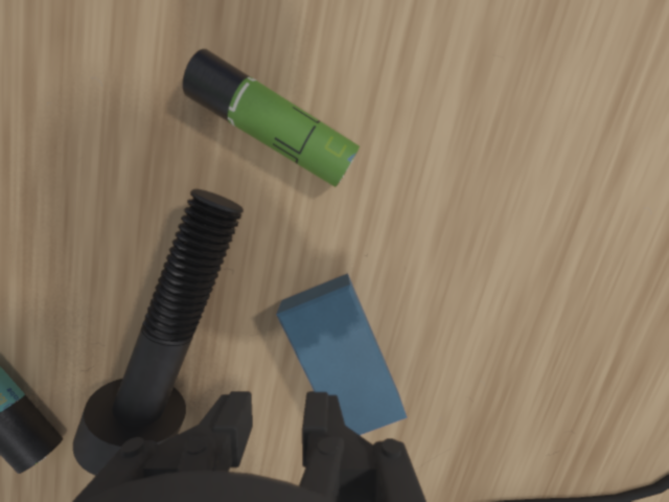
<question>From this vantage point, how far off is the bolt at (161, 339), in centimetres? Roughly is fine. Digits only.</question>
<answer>12</answer>
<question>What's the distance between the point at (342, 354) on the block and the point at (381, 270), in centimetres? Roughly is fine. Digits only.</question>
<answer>4</answer>
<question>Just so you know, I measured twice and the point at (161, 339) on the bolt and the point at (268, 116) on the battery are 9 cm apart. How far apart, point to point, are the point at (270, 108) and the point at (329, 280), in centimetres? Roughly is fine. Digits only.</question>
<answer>7</answer>
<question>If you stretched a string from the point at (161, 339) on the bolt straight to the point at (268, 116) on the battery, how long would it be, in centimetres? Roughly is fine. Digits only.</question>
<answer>9</answer>
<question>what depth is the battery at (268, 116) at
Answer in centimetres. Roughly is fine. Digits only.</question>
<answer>11</answer>
